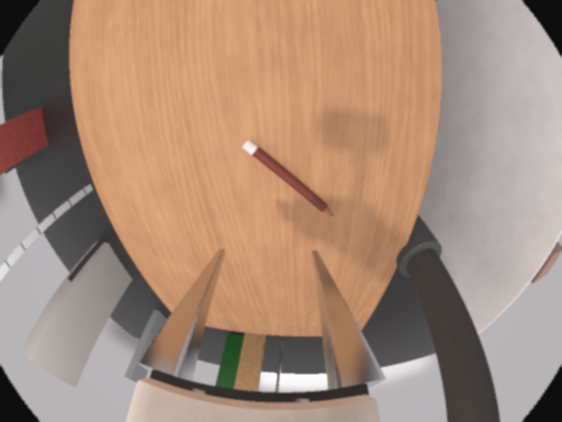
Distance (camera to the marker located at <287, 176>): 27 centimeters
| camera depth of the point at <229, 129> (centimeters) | 25 |
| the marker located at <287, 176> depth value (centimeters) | 27 |
